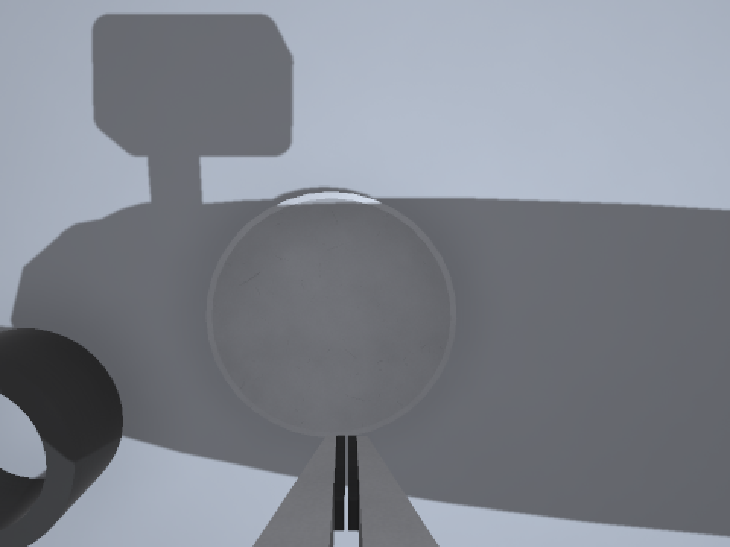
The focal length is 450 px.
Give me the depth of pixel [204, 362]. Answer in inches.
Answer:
10 in.
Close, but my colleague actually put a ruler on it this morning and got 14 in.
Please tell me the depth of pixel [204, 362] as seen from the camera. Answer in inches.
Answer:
14 in.
